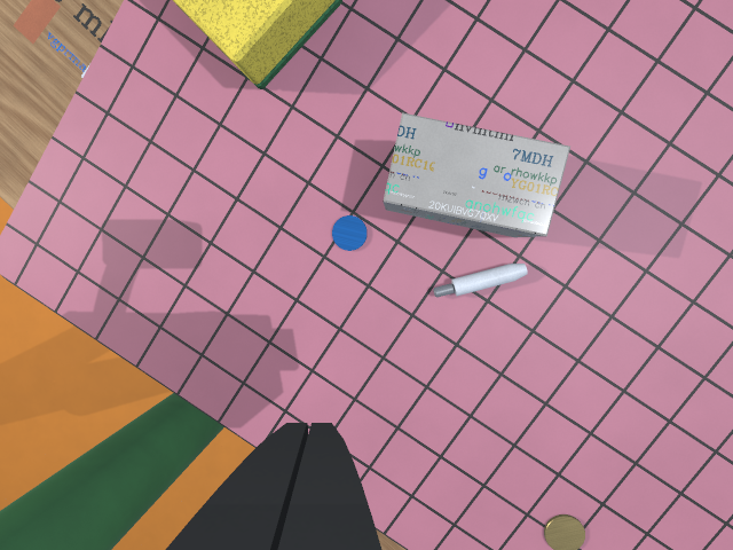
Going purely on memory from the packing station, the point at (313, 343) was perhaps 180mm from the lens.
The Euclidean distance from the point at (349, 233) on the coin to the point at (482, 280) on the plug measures 75mm.
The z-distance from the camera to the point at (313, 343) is 224mm.
